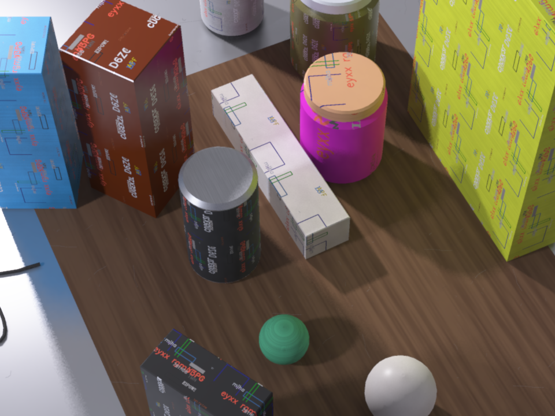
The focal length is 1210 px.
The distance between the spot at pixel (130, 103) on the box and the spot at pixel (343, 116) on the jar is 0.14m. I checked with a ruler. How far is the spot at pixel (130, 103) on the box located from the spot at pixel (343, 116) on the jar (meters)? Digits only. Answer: 0.14
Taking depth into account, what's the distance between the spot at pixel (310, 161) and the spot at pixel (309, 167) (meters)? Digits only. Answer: 0.005
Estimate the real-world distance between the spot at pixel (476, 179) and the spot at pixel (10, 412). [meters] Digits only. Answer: 0.333
